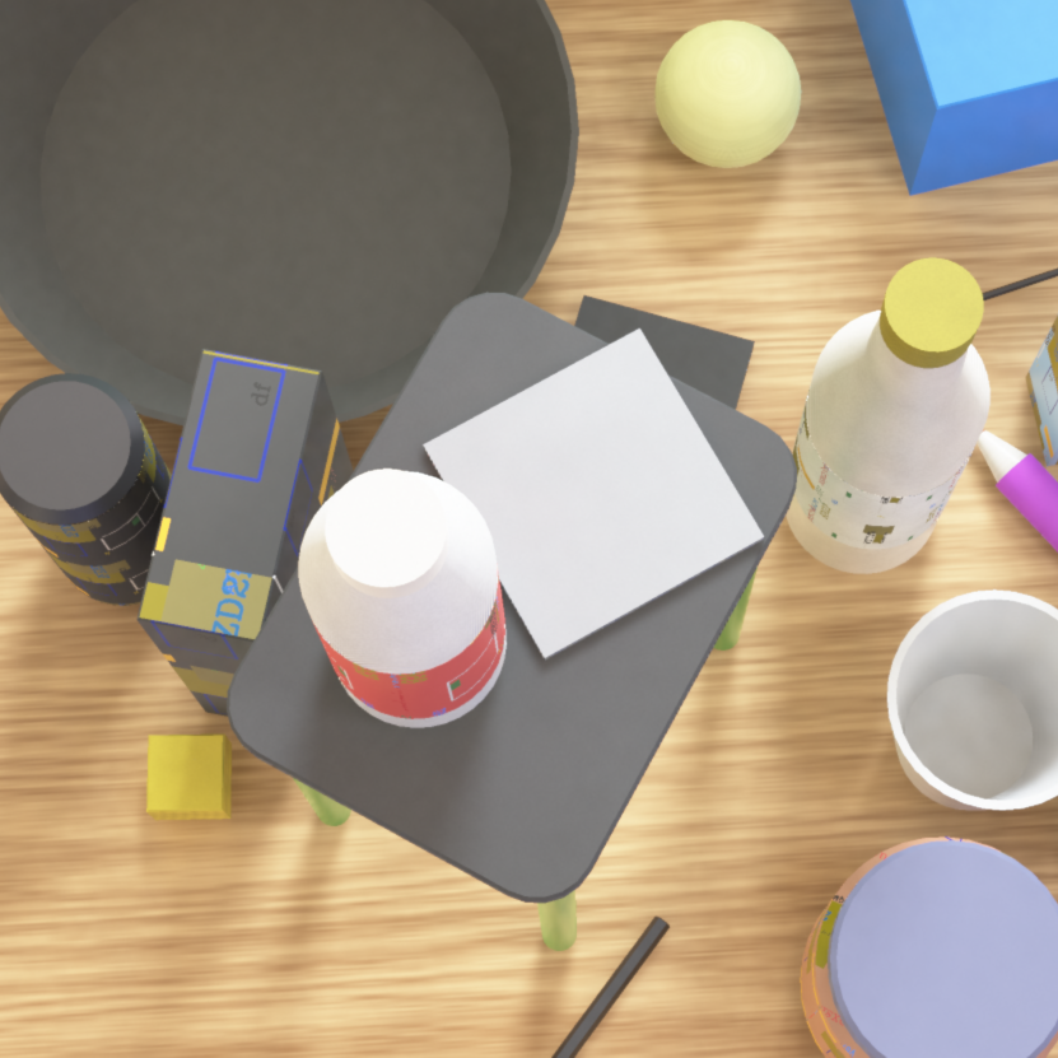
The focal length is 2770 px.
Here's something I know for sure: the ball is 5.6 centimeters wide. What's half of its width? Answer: 2.8 centimeters
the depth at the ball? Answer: 105.4 centimeters
